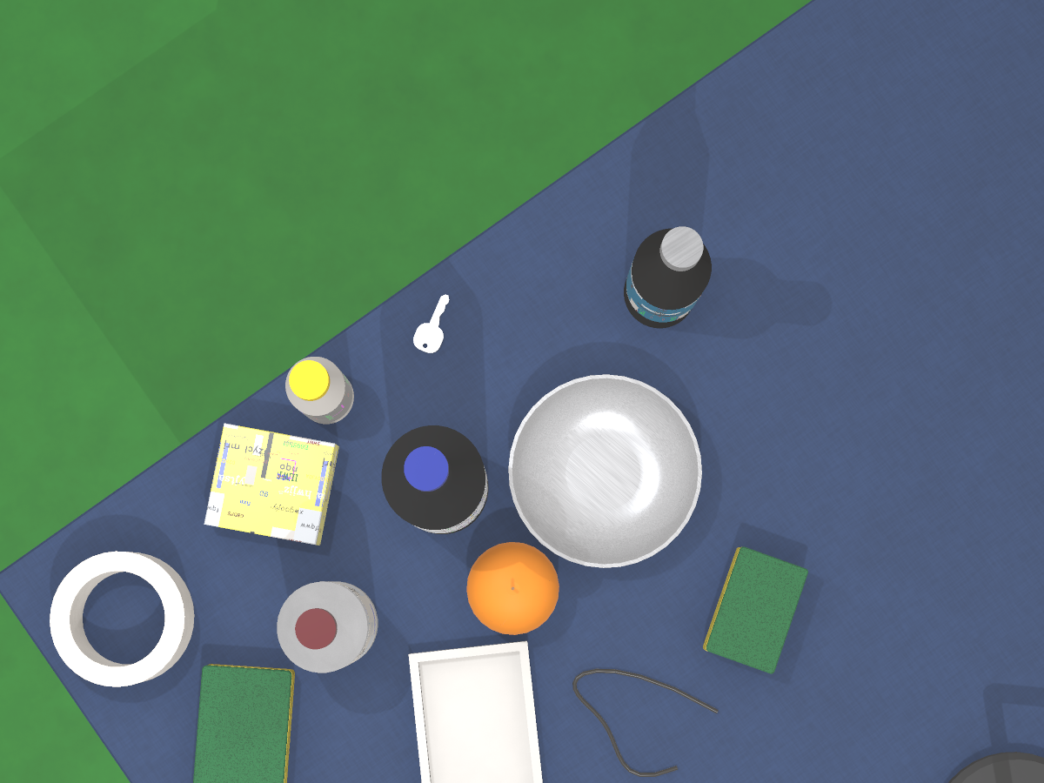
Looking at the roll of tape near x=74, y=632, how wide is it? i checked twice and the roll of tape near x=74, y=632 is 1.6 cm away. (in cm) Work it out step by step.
1.6 cm can't be right, so I'll go by the picture.
Depth: about 160.3 cm
Edges: (50, 619), (193, 619)
Apparent size = 193 - 50 = 143 px
Focal length: about 2010 px
Actual size = depth * apparent size / focal length = 160.3 * 143 / 2010 = 11.4 cm
